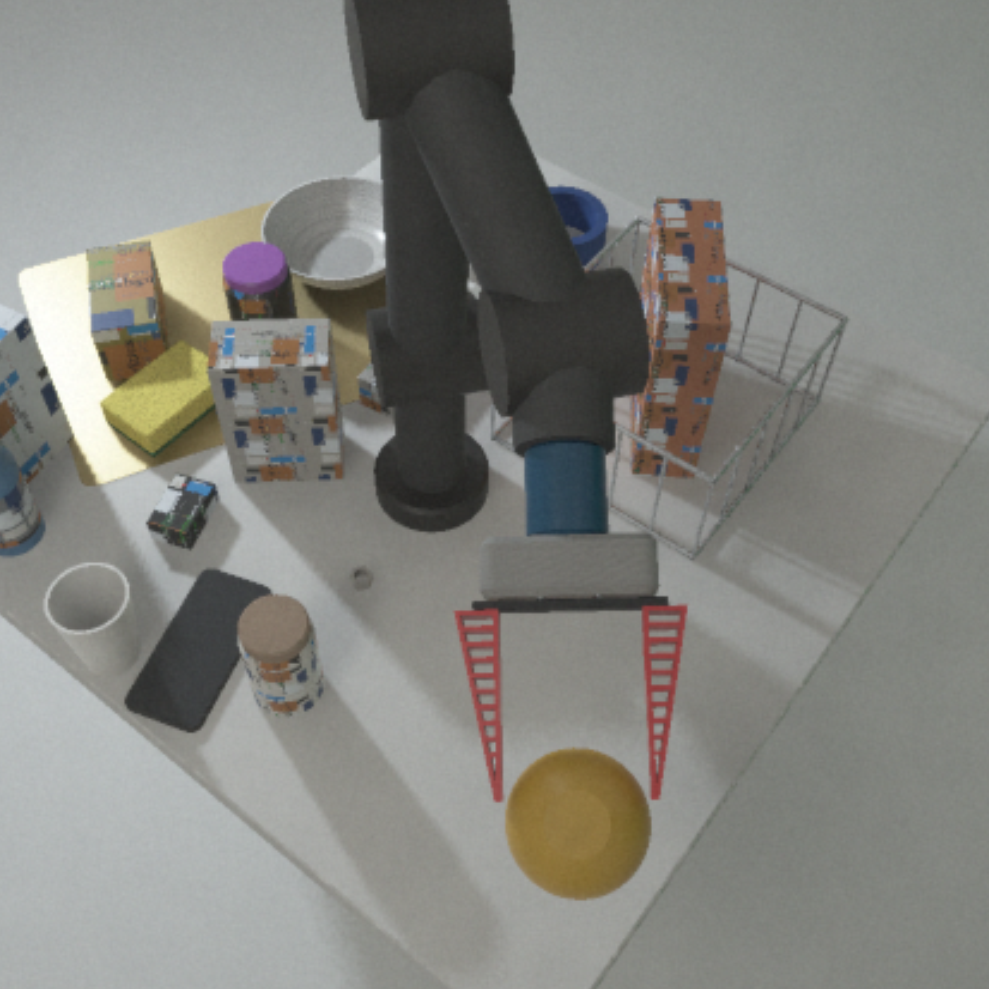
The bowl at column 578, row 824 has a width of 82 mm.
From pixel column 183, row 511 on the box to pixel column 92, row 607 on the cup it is 126 mm.
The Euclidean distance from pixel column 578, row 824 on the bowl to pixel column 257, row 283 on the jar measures 689 mm.
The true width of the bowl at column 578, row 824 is 82 mm.
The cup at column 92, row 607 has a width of 96 mm.
